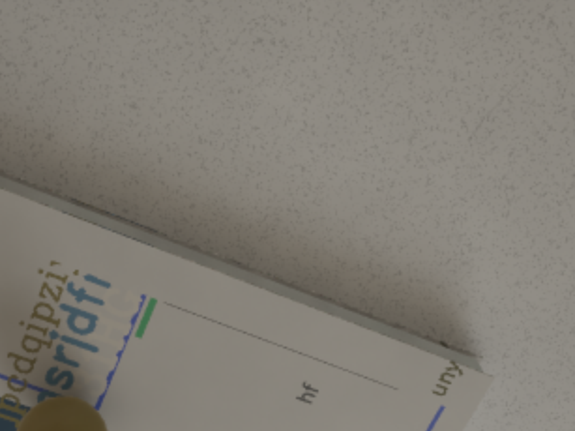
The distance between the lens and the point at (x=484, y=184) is 27 centimetres.
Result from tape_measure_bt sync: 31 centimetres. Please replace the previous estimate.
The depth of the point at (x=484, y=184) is 31 centimetres.
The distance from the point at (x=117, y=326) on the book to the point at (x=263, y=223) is 7 centimetres.
